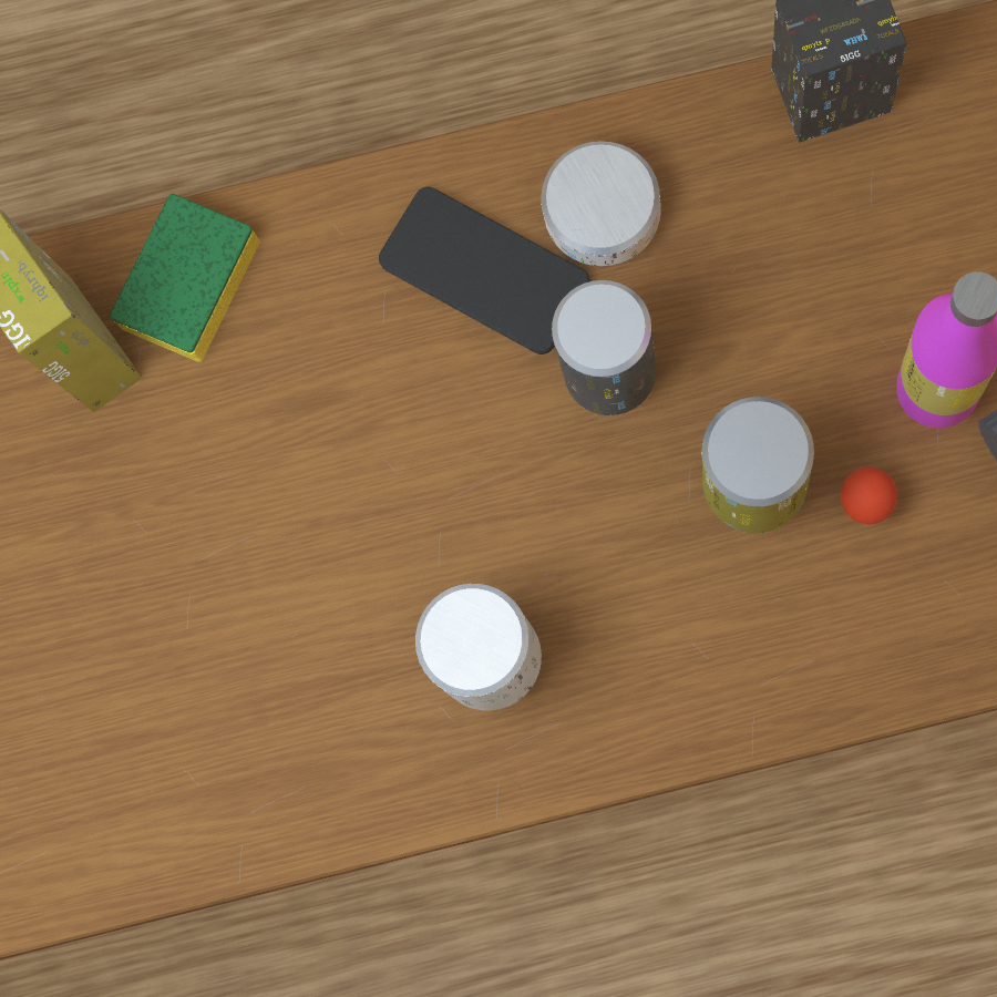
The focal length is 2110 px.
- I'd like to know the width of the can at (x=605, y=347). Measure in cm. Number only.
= 6
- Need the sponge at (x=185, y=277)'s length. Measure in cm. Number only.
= 10
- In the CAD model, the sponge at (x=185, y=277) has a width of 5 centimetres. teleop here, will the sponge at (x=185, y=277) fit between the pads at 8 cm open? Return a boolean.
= true
